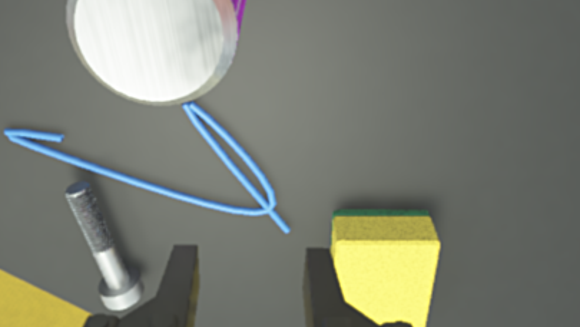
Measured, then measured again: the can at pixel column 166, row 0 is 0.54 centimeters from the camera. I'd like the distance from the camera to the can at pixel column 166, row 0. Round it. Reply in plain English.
It looks closer to 15 centimeters, so I'd double-check that 0.54 centimeters.
